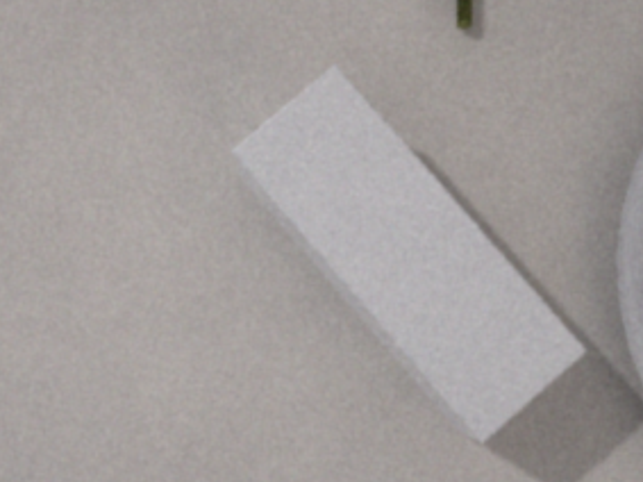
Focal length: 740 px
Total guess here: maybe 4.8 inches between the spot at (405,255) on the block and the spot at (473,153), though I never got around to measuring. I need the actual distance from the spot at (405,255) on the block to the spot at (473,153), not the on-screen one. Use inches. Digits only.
3.6
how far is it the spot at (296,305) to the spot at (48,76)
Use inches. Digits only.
6.7
